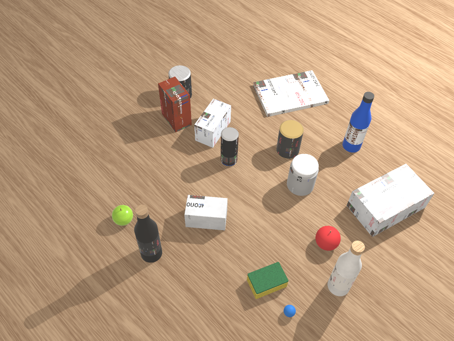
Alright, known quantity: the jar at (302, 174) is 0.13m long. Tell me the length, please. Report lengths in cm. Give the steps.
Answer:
Actual span ≈ 13.0 cm (from the question)
No estimate is needed, so the answer is 13.0 cm.
